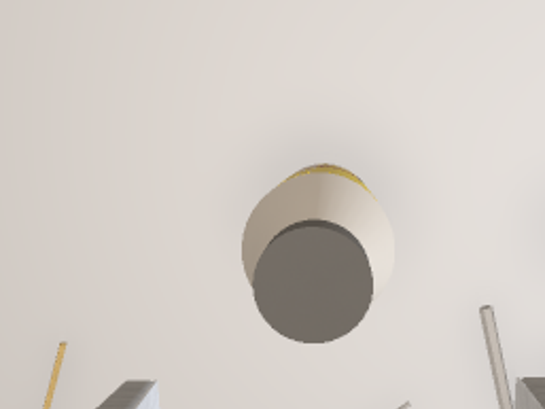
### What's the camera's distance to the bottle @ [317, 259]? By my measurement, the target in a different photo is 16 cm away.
13.1 cm

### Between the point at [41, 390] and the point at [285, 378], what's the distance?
13.1 cm

